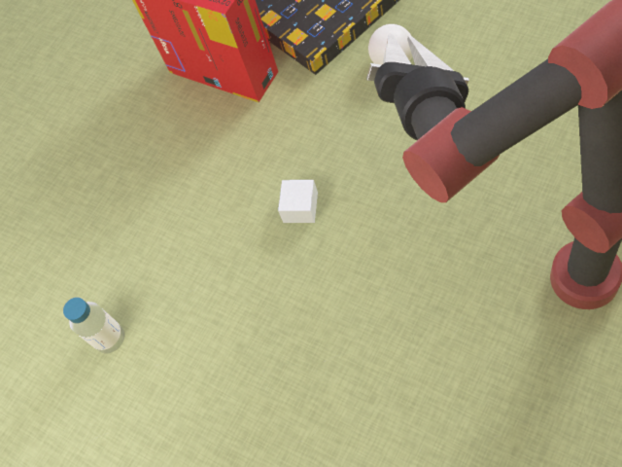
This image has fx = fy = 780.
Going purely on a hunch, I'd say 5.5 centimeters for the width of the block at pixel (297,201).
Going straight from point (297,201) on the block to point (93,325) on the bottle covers 31.2 centimeters.
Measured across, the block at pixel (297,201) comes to 4.9 centimeters.
